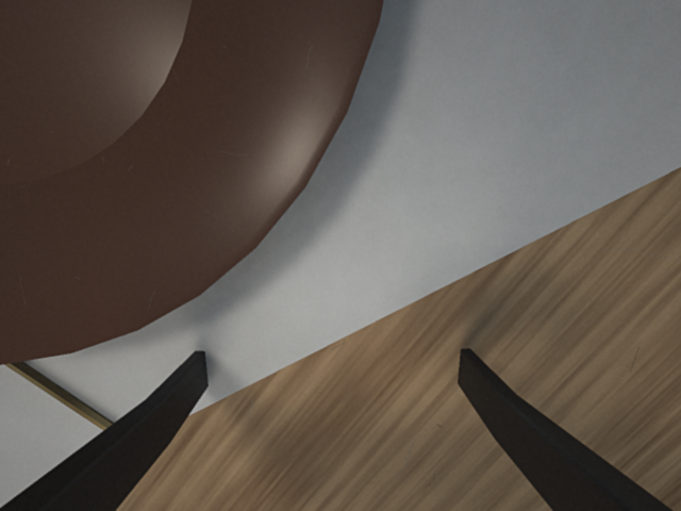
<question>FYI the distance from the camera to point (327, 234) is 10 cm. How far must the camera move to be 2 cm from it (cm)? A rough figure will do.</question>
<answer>8 cm</answer>
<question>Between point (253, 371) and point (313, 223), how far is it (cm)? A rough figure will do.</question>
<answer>6 cm</answer>
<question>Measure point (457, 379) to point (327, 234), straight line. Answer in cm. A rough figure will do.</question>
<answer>8 cm</answer>
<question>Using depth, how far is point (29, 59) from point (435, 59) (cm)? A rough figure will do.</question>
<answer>12 cm</answer>
